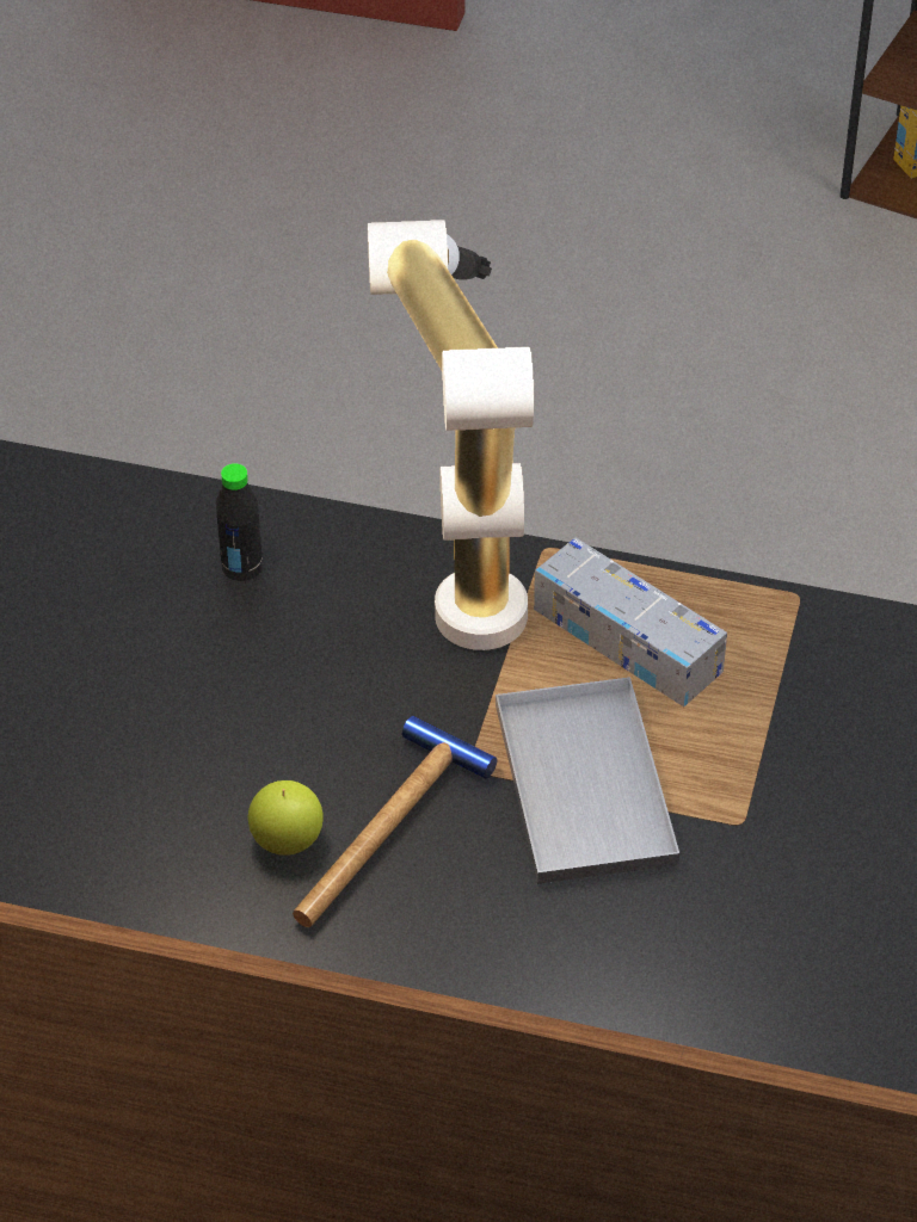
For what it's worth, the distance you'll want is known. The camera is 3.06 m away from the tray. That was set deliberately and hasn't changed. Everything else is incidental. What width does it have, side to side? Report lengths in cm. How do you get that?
Distance = 306.0 cm (from the question)
Edge pixels: (518, 796), (654, 764)
Apparent size = sqrt((654 - 518)^2 + (796 - 764)^2) = 140 px
Focal length ≈ 2810 px
Real size = distance * apparent size / focal length = 306.0 * 140 / 2810 = 15.2 cm
